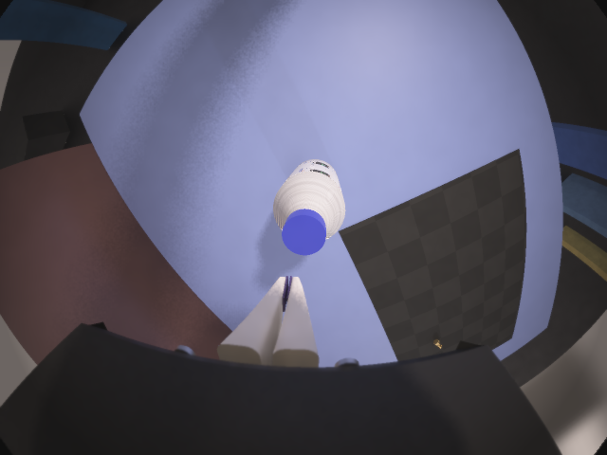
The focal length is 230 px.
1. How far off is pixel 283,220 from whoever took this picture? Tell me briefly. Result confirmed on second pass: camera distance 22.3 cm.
22.3 cm, going by the figure you gave.
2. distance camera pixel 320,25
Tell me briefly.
26.9 cm.
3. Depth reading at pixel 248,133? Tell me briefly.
The depth is 35.5 cm.
